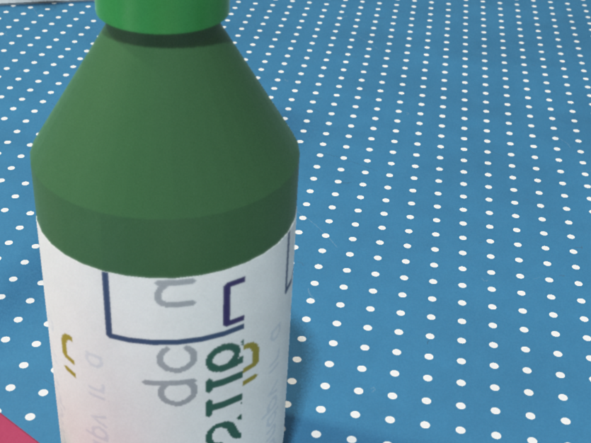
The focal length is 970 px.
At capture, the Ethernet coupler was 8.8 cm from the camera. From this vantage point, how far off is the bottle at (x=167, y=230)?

21 cm

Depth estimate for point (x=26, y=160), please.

44.6 cm

